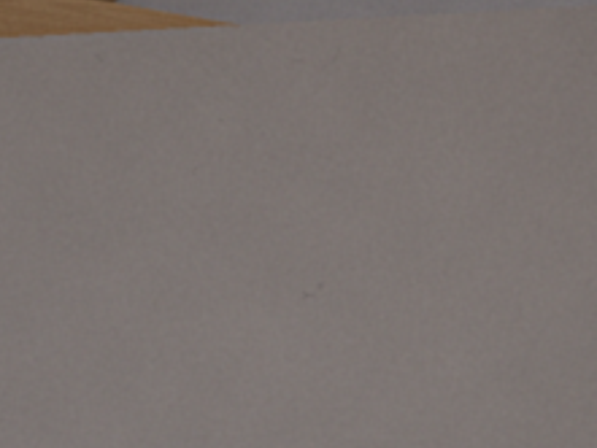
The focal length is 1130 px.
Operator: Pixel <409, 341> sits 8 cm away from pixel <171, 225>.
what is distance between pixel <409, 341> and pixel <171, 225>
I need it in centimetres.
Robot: 8 centimetres.
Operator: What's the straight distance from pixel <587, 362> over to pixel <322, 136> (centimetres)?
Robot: 11.7 centimetres.
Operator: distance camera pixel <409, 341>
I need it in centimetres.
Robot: 29.2 centimetres.
